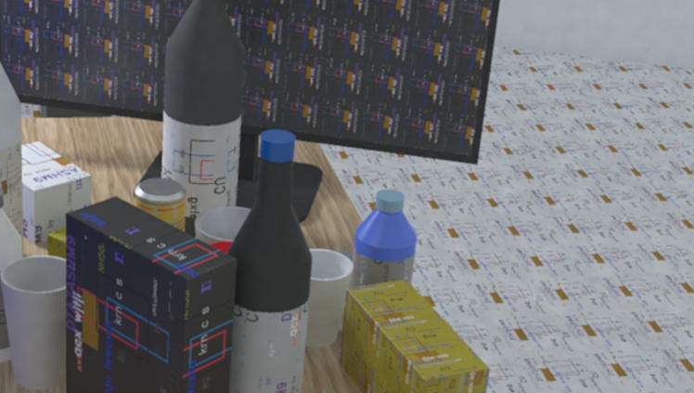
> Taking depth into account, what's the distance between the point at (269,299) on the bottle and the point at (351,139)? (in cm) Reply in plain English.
Roughly 55.4 centimeters in a straight line.
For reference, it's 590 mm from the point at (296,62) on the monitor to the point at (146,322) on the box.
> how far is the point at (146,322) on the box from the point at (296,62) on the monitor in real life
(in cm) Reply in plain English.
It's 59 centimeters.
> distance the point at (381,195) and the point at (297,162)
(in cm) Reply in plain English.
Straight line: 41.7 centimeters.
